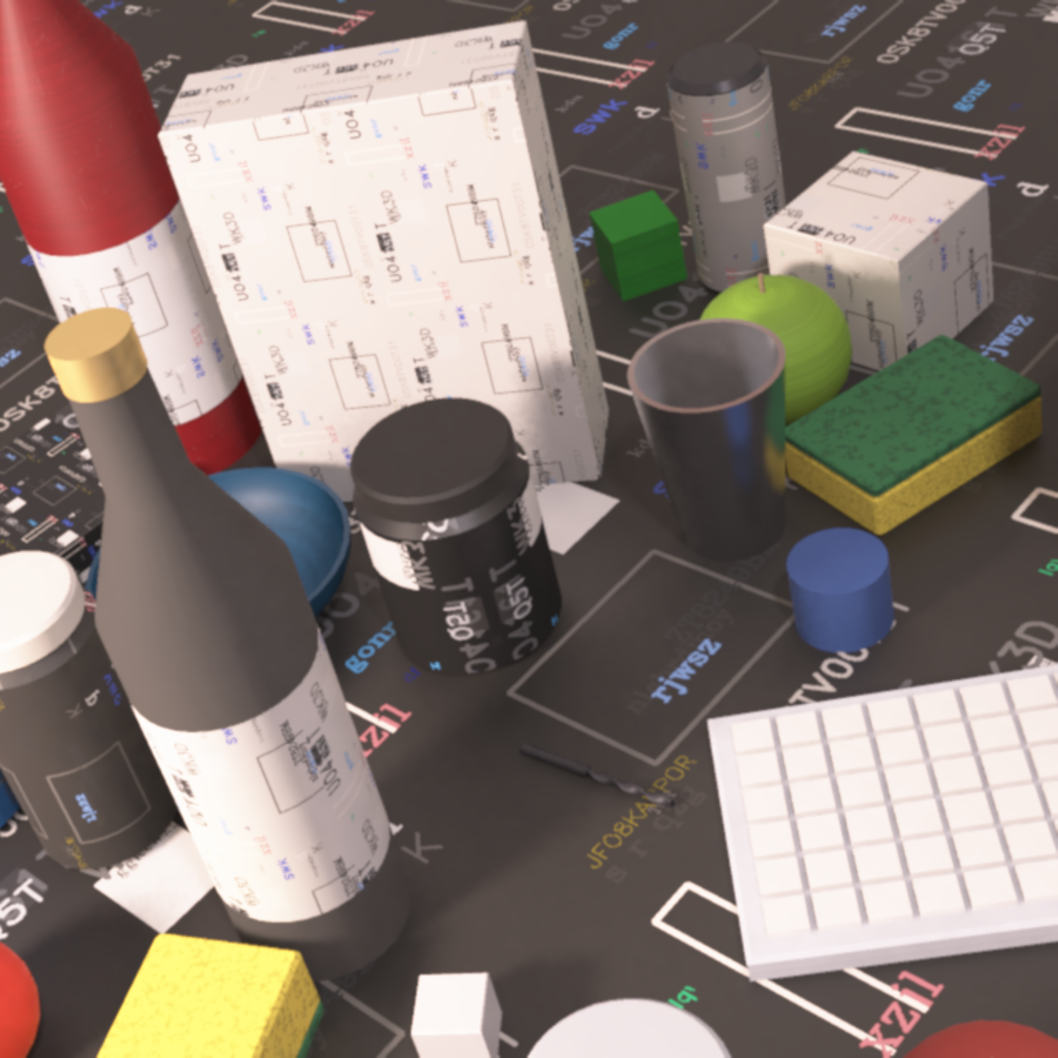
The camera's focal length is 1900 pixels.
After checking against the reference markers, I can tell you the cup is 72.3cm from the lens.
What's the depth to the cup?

That's 72.3cm.

